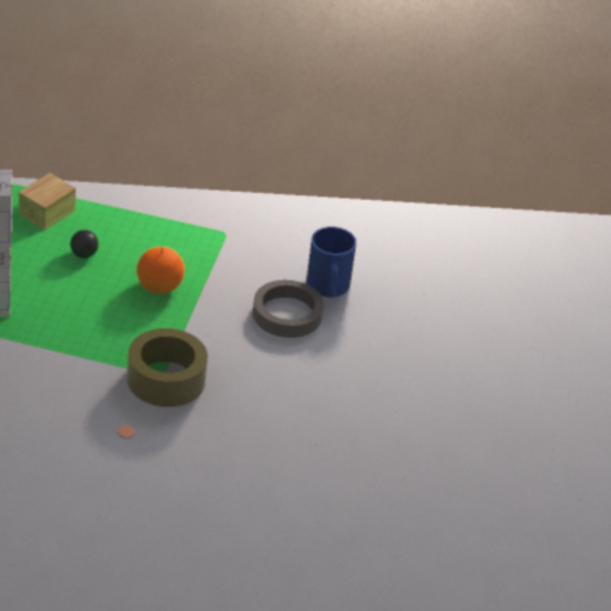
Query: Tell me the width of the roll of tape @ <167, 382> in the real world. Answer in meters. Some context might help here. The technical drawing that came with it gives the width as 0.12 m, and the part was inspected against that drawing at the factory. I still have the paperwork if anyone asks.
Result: 0.12 m
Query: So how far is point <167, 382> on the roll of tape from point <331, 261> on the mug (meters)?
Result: 0.38 m
